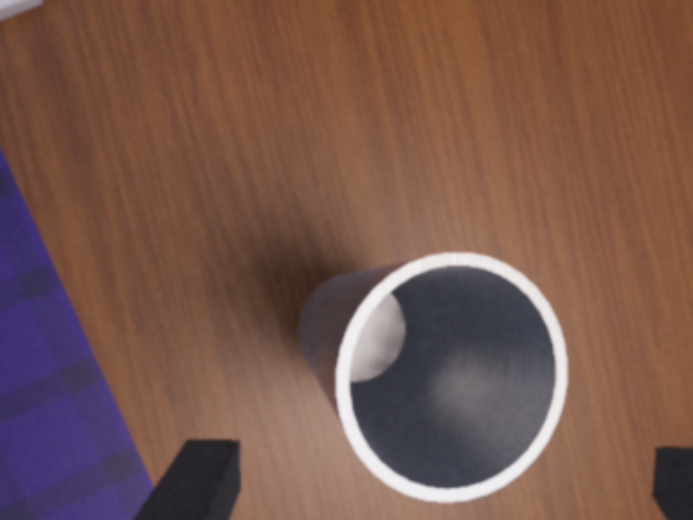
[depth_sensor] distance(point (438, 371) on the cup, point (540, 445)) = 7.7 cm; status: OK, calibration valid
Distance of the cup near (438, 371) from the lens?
30.7 cm.

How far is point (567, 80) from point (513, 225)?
7.8 cm.

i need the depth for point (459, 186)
35.5 cm.

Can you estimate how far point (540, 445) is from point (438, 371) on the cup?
7.7 cm.

